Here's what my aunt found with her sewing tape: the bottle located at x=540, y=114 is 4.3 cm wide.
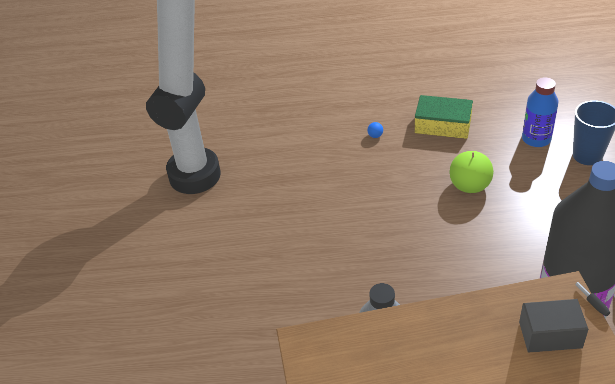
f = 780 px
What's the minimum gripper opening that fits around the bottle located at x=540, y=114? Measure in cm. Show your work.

Physical span ≈ 4.3 cm (given)
So the width is 4.3 cm.
